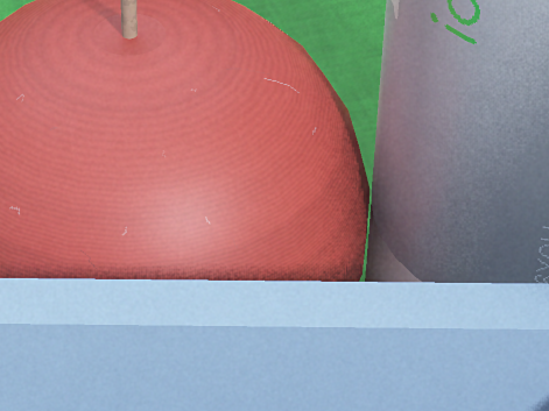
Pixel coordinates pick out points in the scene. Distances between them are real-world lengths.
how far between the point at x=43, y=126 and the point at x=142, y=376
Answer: Estimated: 0.054 meters.
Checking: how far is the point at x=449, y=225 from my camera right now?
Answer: Approximately 0.31 meters.
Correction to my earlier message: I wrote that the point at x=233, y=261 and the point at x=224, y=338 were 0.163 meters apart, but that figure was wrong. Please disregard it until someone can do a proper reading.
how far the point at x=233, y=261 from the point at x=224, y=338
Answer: I get 0.042 meters.
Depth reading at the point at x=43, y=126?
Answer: About 0.304 meters from the camera.
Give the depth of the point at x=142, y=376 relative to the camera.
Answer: It's about 0.267 meters away.
